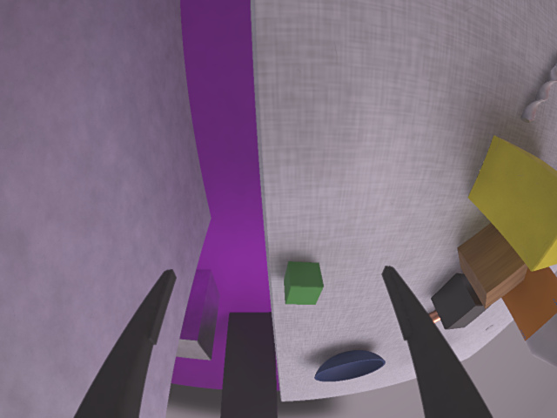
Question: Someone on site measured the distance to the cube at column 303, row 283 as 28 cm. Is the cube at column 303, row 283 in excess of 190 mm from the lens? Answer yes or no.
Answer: Yes

